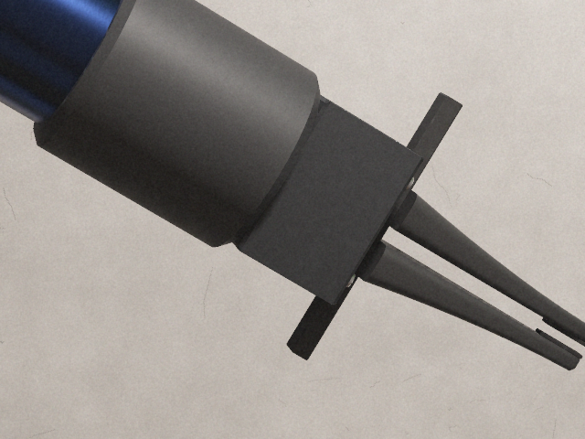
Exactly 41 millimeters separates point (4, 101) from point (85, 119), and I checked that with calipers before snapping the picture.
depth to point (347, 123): 968 millimeters.
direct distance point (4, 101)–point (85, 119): 41 millimeters.
